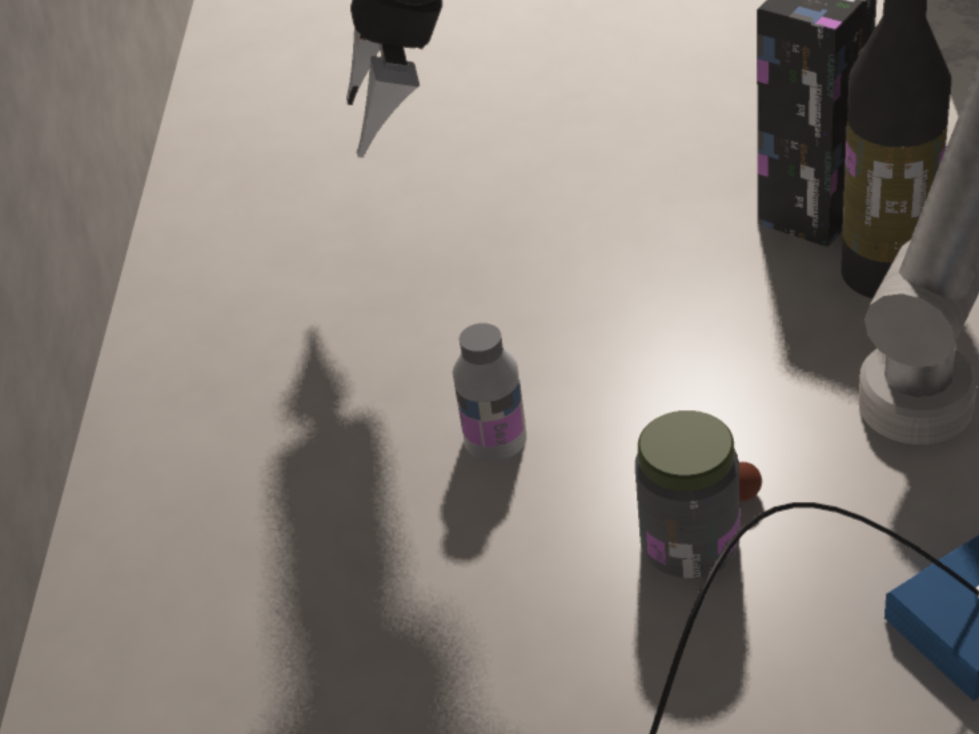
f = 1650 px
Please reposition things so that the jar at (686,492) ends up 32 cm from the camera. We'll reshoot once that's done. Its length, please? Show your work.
Depth ≈ 110.6 cm
Opposite edges: (686, 410), (686, 577)
Span in the image = 577 - 410 = 167 px
Physical span = depth × span in the image / focal length = 110.6 × 167 / 1650 = 11.2 cm
